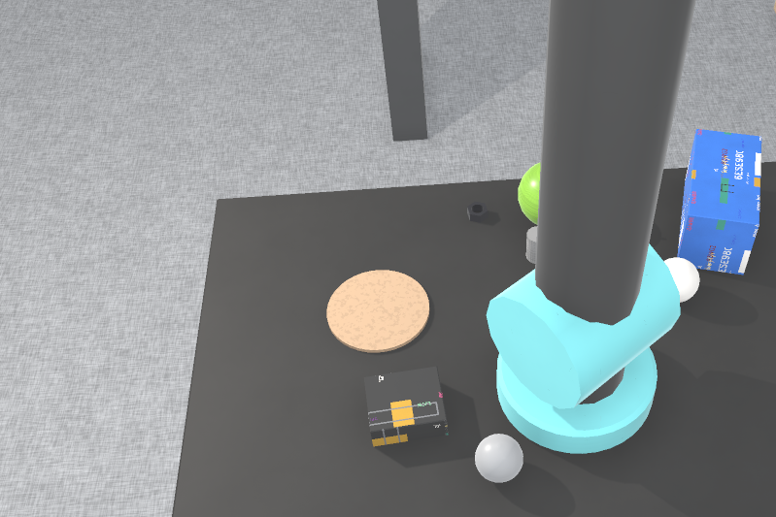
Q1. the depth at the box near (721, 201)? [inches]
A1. Approximately 34 inches

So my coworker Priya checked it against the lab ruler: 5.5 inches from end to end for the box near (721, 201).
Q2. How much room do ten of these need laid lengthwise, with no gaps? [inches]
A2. 55 inches

